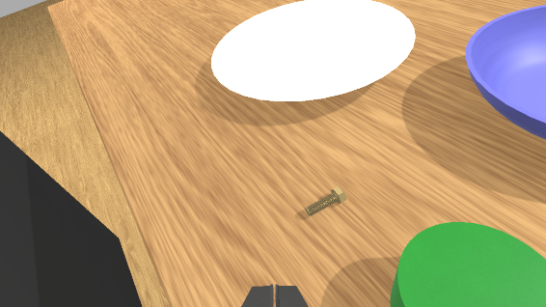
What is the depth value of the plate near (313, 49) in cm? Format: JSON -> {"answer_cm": 30.9}
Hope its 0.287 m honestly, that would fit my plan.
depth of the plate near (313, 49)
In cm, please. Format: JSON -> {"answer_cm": 30.9}
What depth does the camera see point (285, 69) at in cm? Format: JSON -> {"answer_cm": 29.3}
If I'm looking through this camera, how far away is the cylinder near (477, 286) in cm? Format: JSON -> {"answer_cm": 11.5}
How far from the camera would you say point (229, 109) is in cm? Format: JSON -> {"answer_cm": 27.3}
